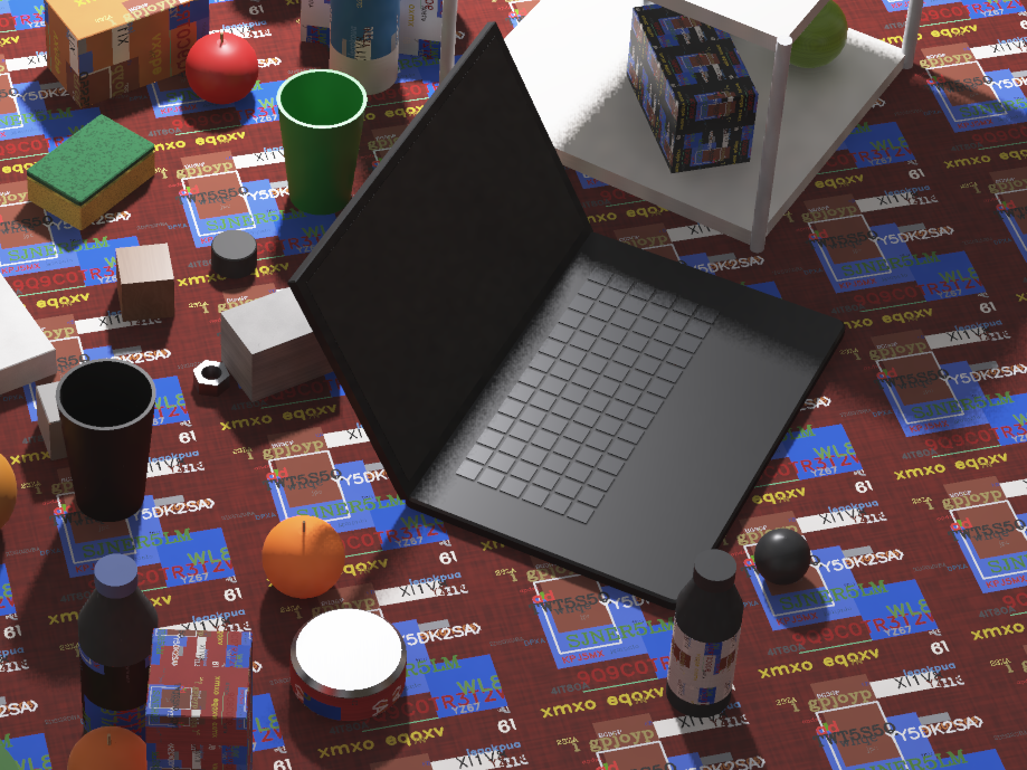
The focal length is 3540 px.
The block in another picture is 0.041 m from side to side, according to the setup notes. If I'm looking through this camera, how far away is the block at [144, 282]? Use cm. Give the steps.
Physical span ≈ 4.6 cm
Edge pixels: (116, 285), (173, 279)
Span in the image = √((173 − 116)² + (285 − 279)²) = 57 px
Distance = focal length × physical span ÷ span in the image = 3540 × 4.6 ÷ 57 = 285.7 cm
